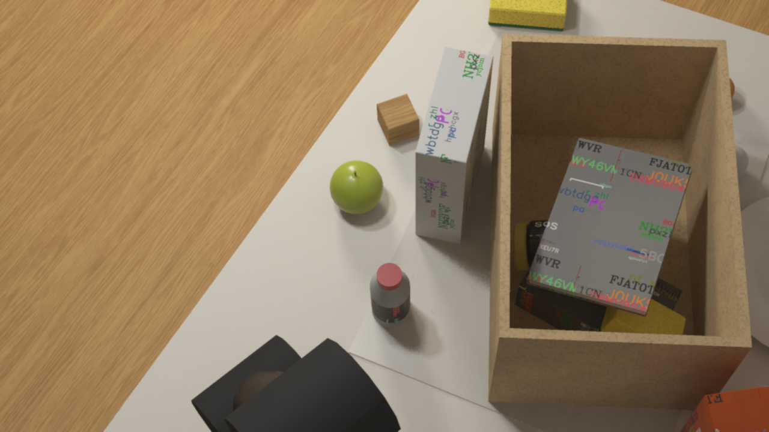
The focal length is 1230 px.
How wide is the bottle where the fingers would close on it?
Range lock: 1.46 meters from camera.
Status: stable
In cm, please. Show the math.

Depth = 146.0 cm (as stated)
Edge pixels: (370, 295), (410, 295)
Size in the image = 410 - 370 = 40 px
Actual size = depth * size in the image / focal length = 146.0 * 40 / 1230 = 4.7 cm
